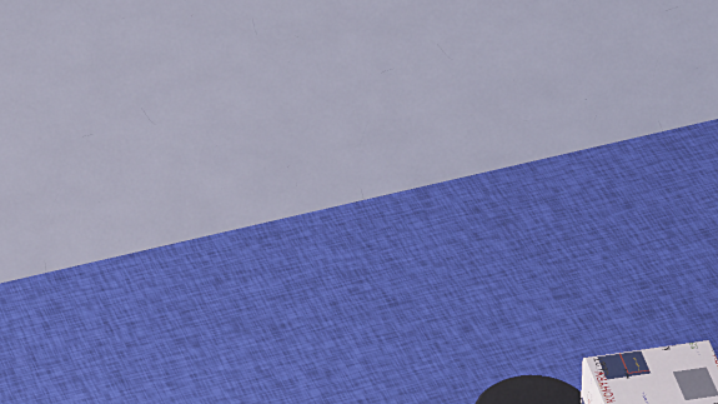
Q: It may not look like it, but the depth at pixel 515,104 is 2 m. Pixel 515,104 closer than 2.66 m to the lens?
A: yes
